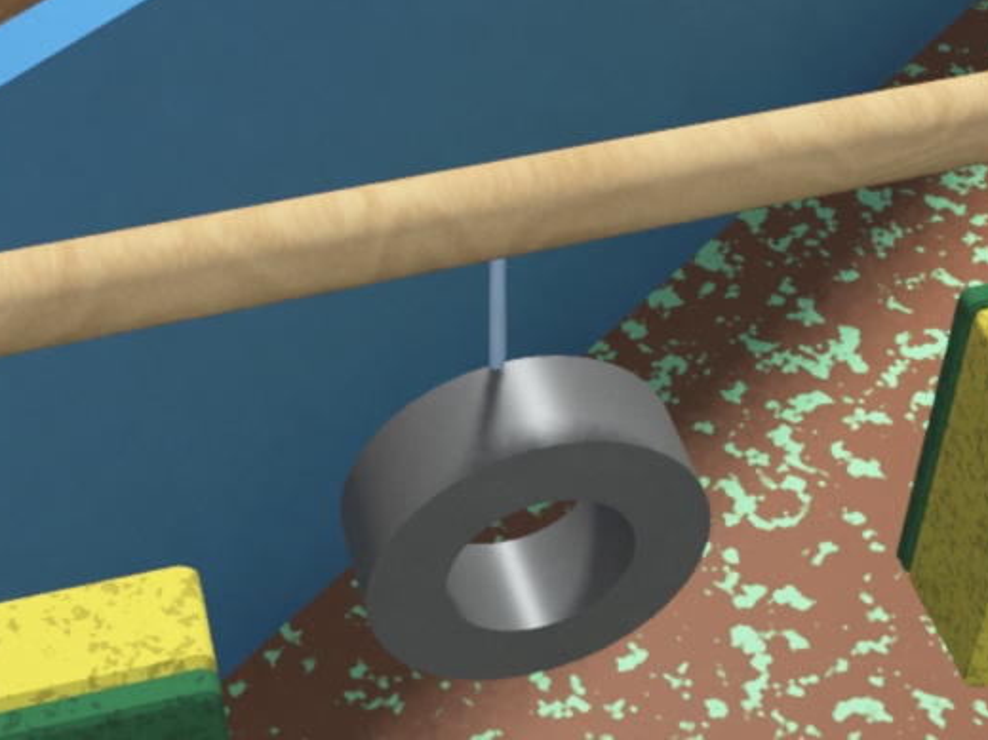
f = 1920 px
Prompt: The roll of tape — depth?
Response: 292 mm.

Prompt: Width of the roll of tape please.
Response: 56 mm.

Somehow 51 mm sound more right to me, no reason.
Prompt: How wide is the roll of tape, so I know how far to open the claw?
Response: 56 mm.

